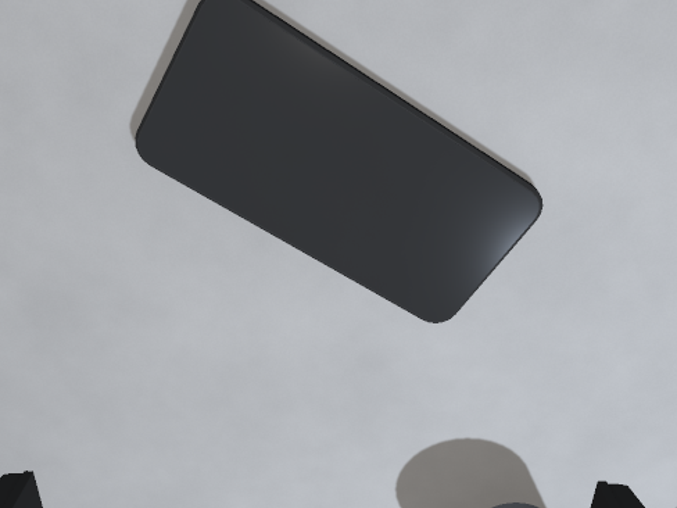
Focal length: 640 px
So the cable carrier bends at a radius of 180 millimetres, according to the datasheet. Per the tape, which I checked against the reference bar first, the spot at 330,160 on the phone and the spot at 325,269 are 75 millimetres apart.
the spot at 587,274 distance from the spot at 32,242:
341 millimetres
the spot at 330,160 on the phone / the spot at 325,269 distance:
75 millimetres
